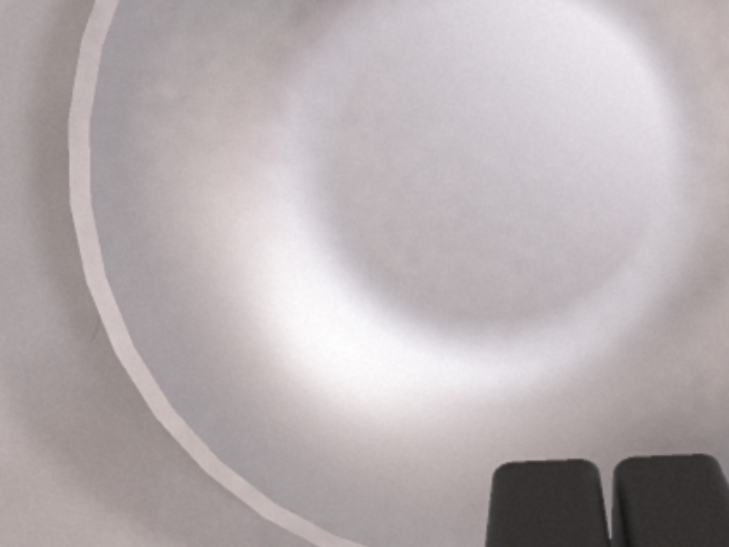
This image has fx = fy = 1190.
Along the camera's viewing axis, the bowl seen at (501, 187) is 0.213 m out.
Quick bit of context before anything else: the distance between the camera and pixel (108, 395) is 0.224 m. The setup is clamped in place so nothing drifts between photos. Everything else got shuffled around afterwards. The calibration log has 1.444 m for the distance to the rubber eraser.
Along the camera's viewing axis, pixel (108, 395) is 0.224 m out.
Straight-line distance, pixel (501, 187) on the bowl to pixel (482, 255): 0.013 m.
